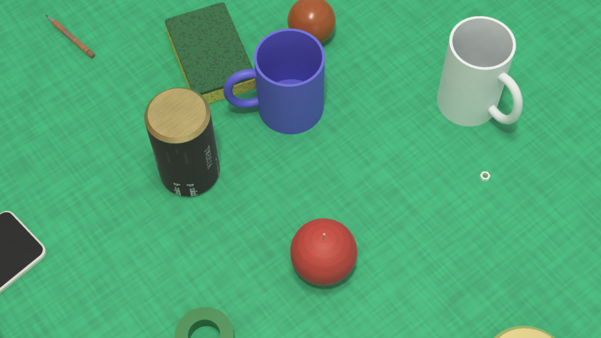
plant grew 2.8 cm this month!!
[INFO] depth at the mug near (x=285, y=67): 108.8 cm
